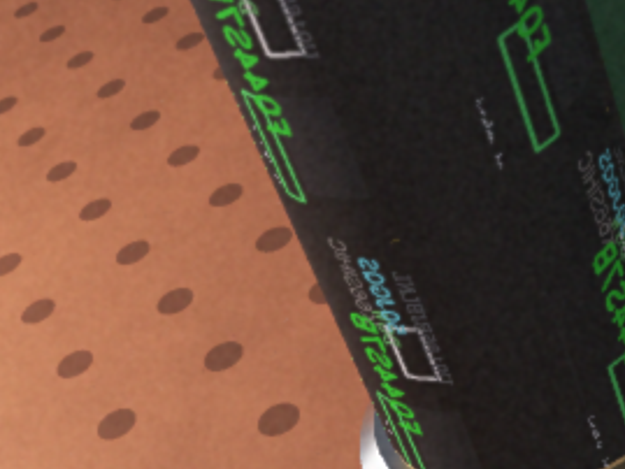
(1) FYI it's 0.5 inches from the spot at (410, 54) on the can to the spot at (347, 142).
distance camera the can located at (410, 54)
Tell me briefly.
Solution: It's 6.2 inches away.
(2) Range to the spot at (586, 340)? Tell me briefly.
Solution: The camera is 7.2 inches from the spot at (586, 340).
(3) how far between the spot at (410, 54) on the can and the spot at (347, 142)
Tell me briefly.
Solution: You said it's 0.5 inches.
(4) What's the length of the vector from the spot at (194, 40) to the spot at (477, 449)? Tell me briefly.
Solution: Straight line: 22.3 inches.
